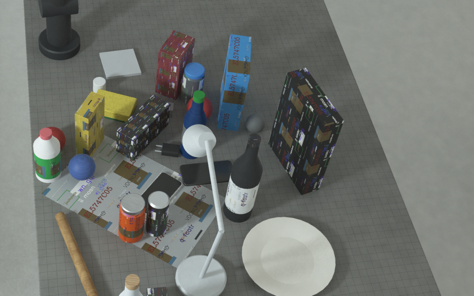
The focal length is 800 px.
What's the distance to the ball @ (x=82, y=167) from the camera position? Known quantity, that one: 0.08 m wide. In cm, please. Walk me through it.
Actual size ~ 8.0 cm (given)
Endpoints: (68, 167), (95, 167)
Size in the image = 95 - 68 = 27 px
Distance = focal length * actual size / size in the image = 800 * 8.0 / 27 = 237.0 cm
